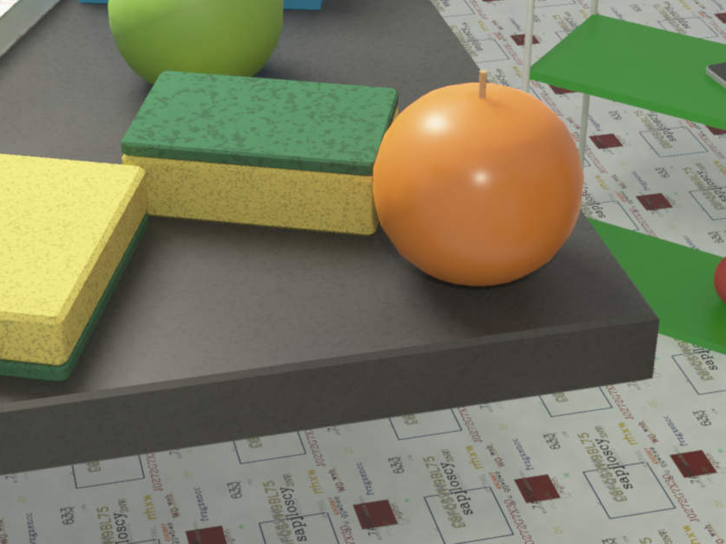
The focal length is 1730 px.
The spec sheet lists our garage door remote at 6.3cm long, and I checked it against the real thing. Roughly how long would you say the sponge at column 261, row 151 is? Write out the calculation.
Depth ~ 65.5 cm
Edges: (123, 138), (374, 161)
Span in pixels = sqrt((374 - 123)**2 + (161 - 138)**2) = 252 px
True span = depth * span in pixels / focal length = 65.5 * 252 / 1730 = 9.5 cm
